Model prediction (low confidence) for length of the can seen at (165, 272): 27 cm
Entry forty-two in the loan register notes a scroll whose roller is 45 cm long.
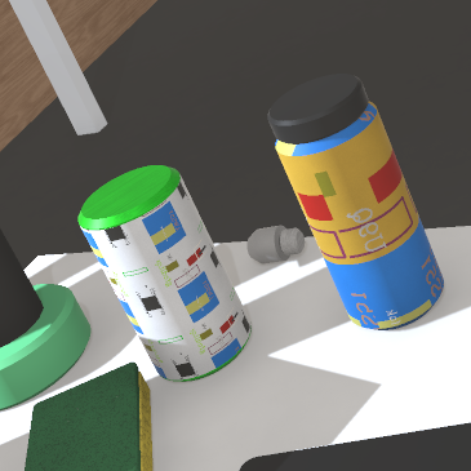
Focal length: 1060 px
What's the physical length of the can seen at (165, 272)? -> Looks like 13 cm.
